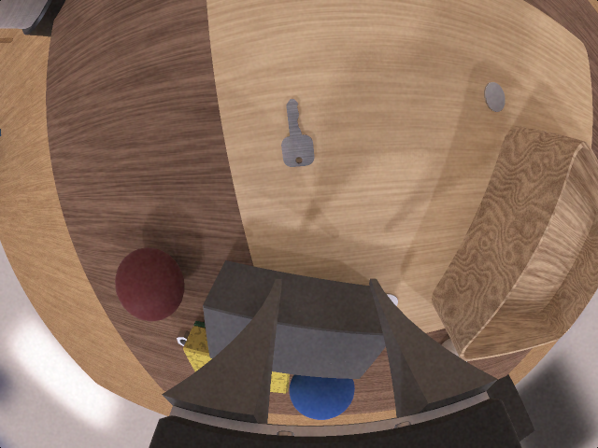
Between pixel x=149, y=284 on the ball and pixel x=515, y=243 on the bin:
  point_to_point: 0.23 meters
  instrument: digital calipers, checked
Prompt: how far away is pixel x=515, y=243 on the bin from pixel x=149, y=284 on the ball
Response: 0.23 meters

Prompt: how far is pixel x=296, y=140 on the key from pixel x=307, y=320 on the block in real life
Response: roughly 0.103 meters

